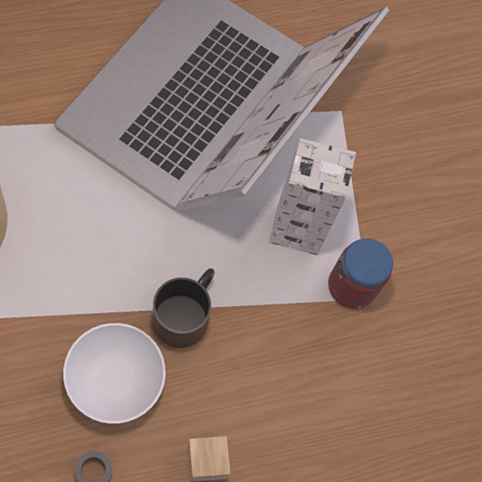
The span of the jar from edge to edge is 0.068m.
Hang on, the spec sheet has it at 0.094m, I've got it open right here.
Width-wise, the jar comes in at 0.094m.
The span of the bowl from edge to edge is 0.186m.
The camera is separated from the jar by 1.661m.
